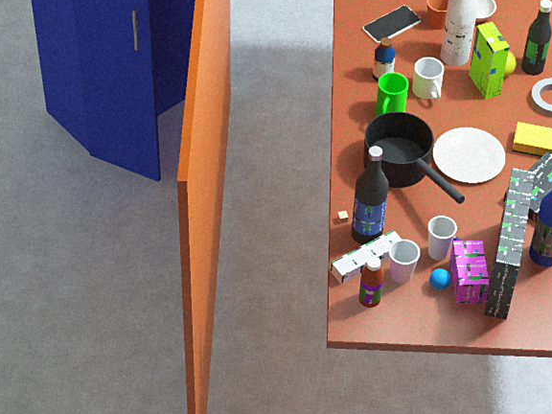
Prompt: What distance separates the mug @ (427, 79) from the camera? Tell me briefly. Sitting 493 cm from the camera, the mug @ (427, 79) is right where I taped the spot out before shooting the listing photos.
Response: I'll go with the given 493 cm.

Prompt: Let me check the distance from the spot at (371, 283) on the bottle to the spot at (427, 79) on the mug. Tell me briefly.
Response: Straight line: 85 cm.

